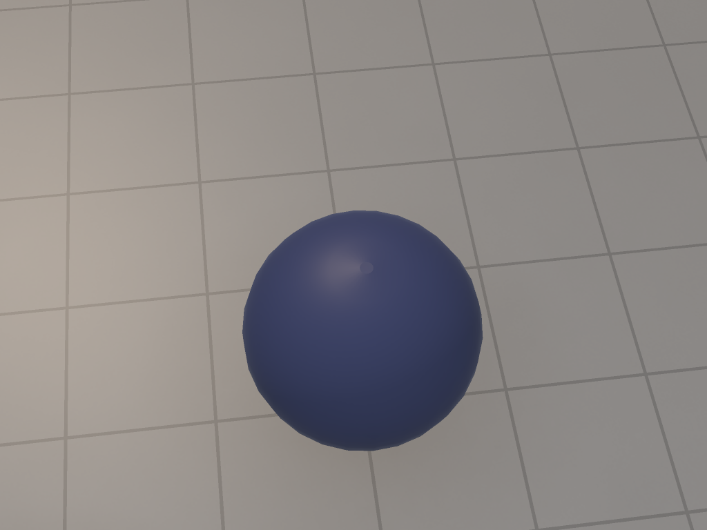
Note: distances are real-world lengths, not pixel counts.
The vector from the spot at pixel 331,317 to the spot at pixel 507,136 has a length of 4.7 in.
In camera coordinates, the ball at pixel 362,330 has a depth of 8.9 in.
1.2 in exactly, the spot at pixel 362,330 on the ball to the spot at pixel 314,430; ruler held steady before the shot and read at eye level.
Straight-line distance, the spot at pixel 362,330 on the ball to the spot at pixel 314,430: 1.2 in.
